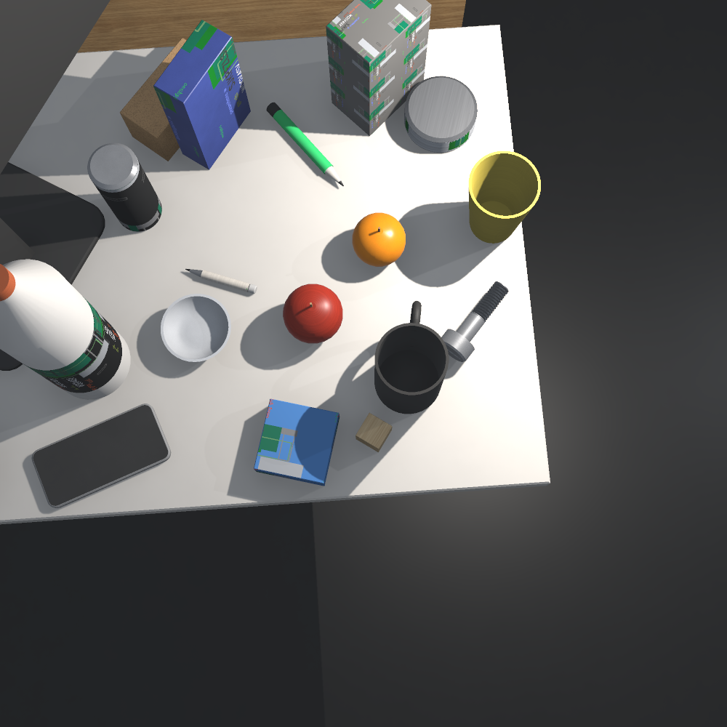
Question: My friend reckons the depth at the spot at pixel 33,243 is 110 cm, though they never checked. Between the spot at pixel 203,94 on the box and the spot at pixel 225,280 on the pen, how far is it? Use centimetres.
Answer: 21 centimeters

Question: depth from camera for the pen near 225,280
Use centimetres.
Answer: 115.1 centimeters

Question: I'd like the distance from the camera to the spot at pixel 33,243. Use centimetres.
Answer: 116.2 centimeters

